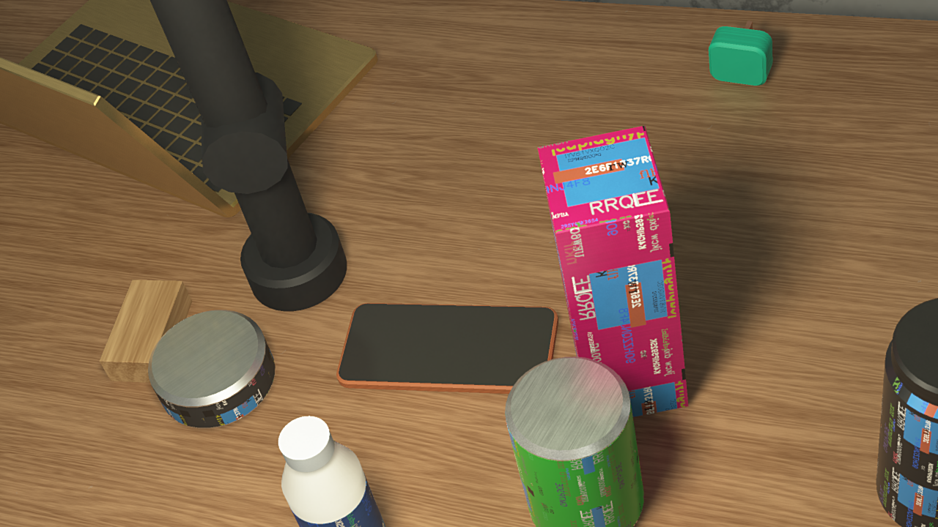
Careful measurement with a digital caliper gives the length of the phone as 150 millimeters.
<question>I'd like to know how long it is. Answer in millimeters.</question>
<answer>150 millimeters</answer>
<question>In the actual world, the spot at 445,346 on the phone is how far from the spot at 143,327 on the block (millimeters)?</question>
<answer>222 millimeters</answer>
